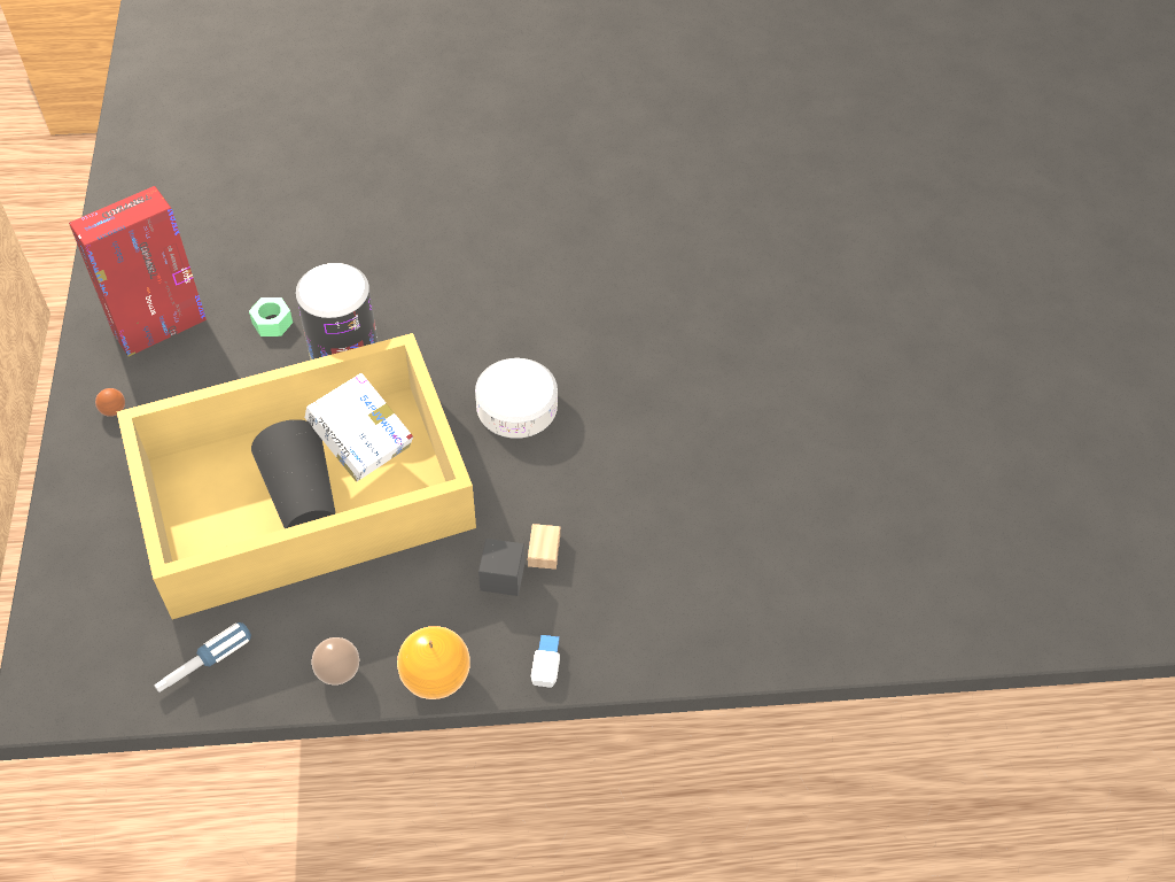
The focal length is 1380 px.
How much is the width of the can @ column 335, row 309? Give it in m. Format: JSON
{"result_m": 0.07}
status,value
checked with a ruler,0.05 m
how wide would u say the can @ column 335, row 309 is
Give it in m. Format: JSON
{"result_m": 0.05}
